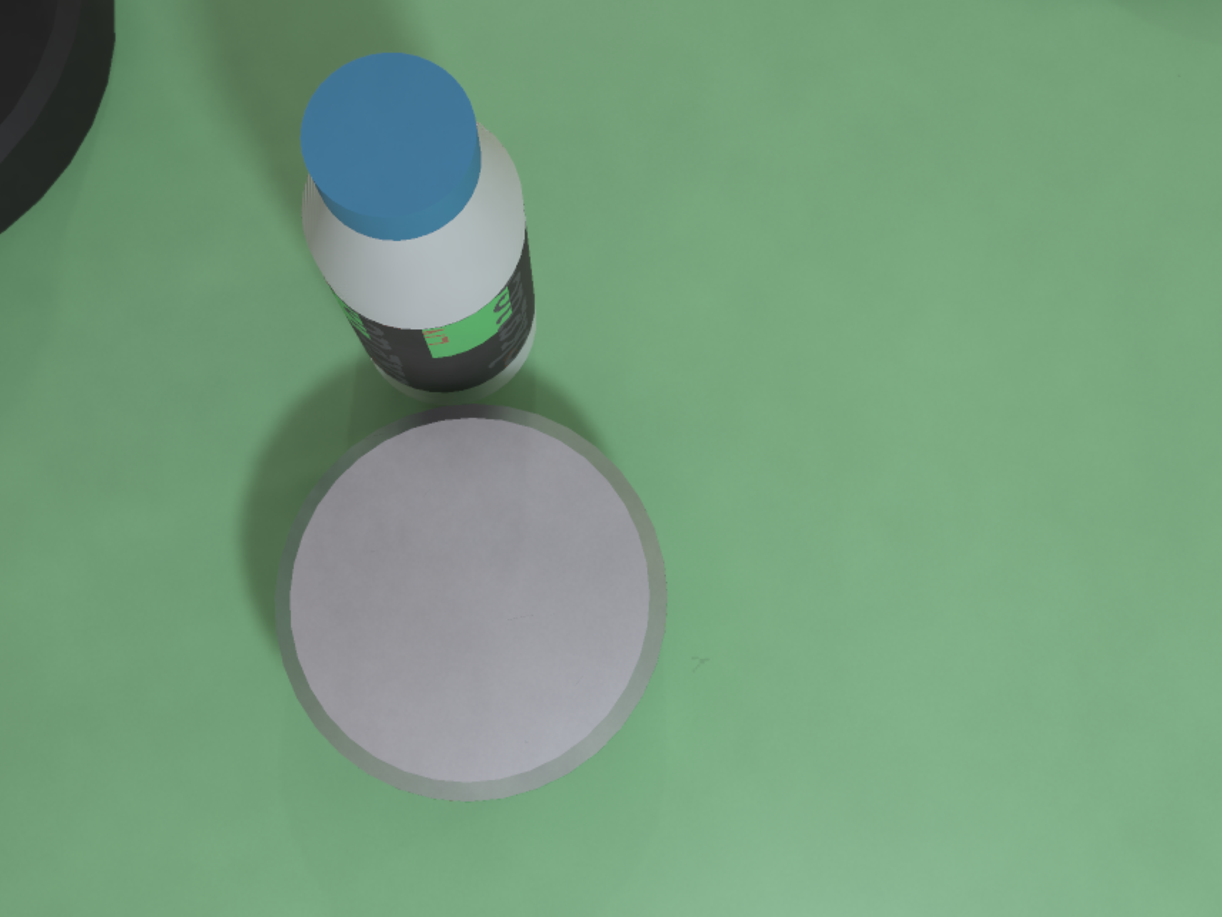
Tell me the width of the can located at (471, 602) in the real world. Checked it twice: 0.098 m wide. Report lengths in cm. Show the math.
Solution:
Actual size: about 9.8 cm (your figure)
Answer: 9.8 cm
